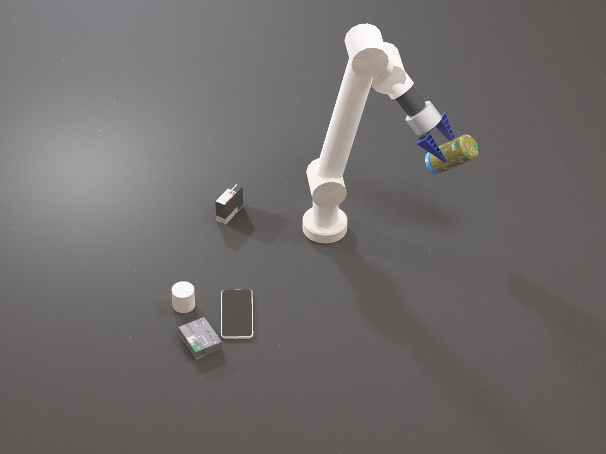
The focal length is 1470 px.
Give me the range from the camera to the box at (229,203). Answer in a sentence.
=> That's 365 centimetres.
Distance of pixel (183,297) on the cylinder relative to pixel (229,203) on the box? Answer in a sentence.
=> They're about 33 centimetres apart.
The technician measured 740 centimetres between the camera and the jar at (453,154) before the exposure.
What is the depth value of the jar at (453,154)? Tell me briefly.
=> From what you told me, 740 centimetres.
